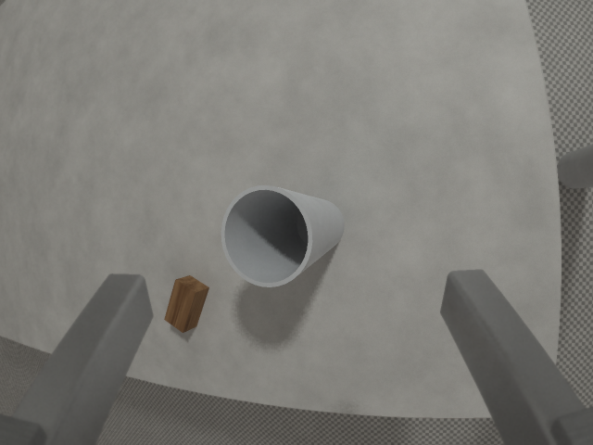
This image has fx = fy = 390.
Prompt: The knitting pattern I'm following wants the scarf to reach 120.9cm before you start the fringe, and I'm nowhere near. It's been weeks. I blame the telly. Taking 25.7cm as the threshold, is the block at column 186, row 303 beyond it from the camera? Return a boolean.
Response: true

